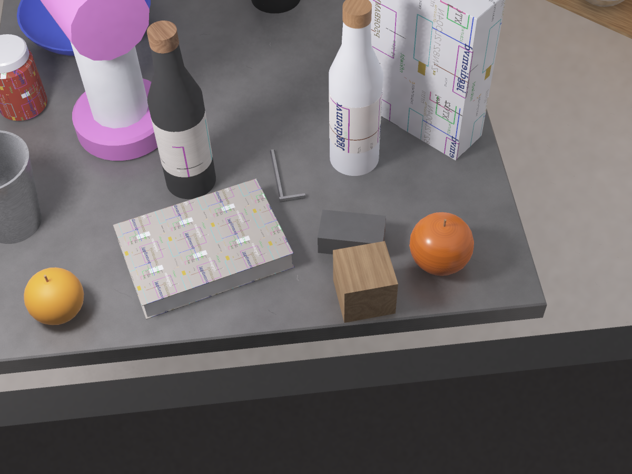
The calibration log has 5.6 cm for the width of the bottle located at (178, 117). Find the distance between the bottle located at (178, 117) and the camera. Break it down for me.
Physical size = 5.6 cm (as stated)
Edge pixels: (150, 115), (203, 103)
Apparent size = √((203 - 150)² + (115 - 103)²) = 54 px
Focal length ≈ 930 px
Depth = focal length × physical size / apparent size = 930 × 5.6 / 54 = 96.4 cm
